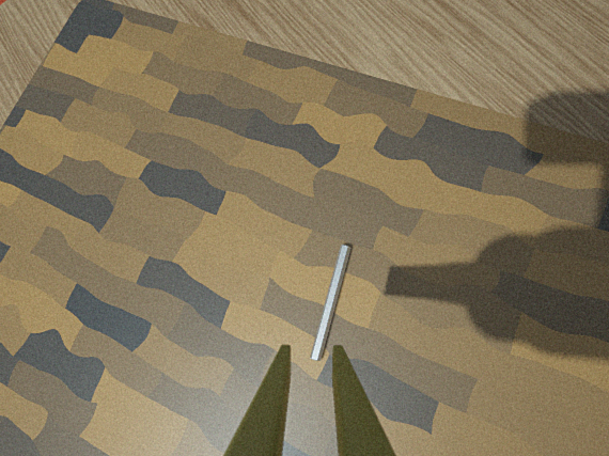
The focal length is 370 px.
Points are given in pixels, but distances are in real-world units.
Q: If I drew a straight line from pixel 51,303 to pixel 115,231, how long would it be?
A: About 3 inches
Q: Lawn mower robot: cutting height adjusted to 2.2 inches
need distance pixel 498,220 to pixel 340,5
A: About 9 inches
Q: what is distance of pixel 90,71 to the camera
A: About 15 inches
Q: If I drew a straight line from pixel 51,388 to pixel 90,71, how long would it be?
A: About 11 inches
